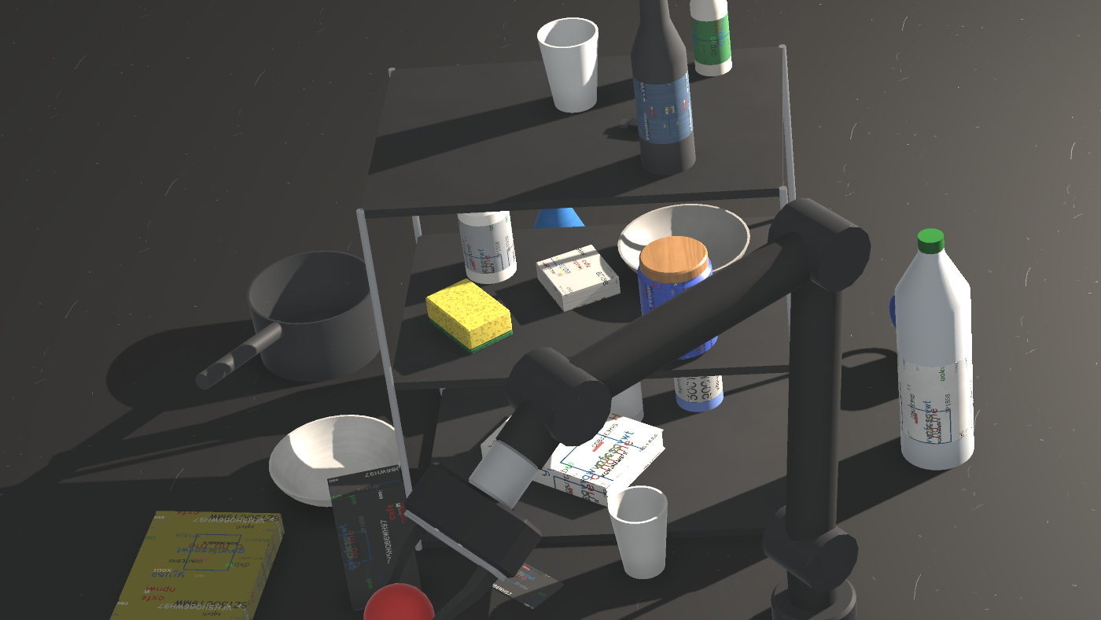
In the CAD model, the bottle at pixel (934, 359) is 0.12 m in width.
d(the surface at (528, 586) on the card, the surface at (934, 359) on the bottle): 0.76 m
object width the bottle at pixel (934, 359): 0.12 m
